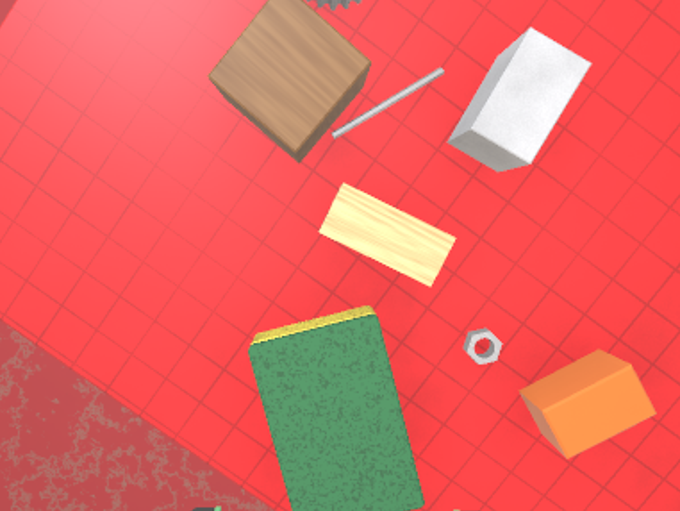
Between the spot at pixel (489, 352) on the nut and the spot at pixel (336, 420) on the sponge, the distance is 89 mm.
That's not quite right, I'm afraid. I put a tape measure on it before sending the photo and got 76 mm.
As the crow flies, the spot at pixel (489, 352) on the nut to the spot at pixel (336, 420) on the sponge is 76 mm.
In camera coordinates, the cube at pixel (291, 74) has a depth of 202 mm.
